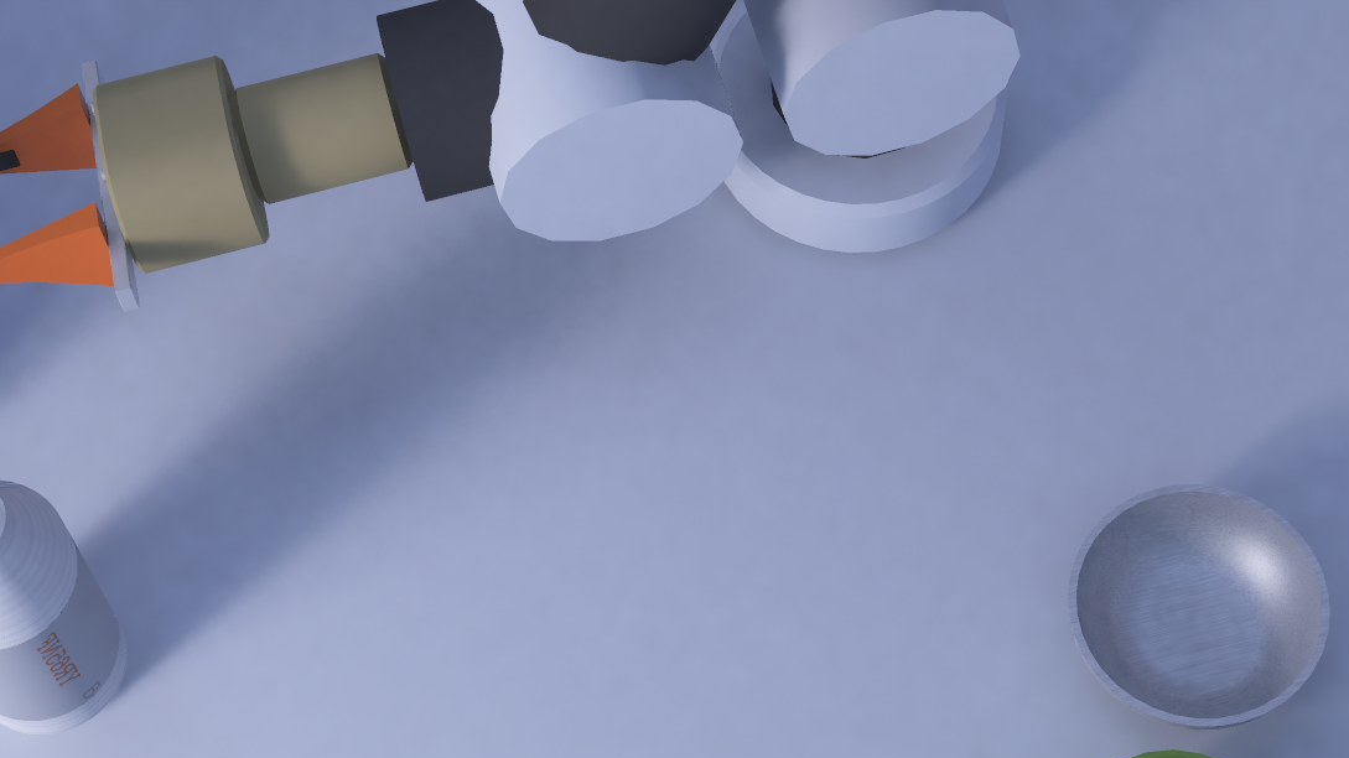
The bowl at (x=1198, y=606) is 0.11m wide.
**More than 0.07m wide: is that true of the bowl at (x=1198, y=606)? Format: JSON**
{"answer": true}

